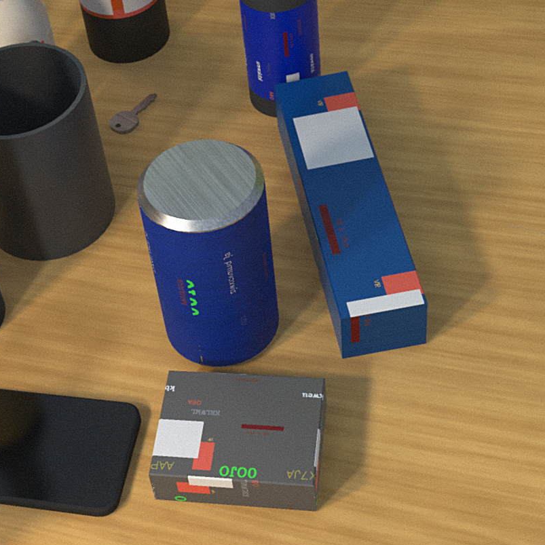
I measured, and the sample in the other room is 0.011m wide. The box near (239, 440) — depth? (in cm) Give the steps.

Actual size ≈ 8.7 cm
Edge pixels: (156, 432), (321, 445)
Size in the image = √((321 - 156)² + (445 - 432)²) = 166 px
Focal length ≈ 1270 px
Depth = focal length · actual size / size in the image = 1270 · 8.7 / 166 = 66.6 cm
